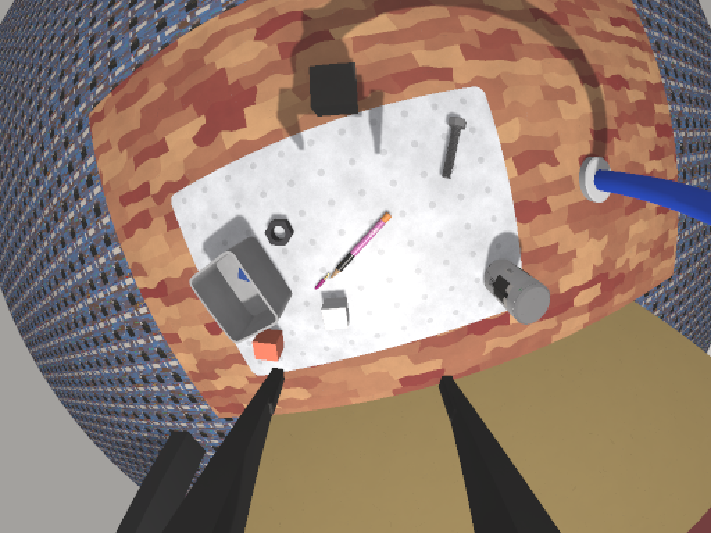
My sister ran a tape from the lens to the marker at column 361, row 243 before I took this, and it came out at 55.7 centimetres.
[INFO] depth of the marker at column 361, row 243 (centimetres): 55.7
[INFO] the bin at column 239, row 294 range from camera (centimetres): 61.4
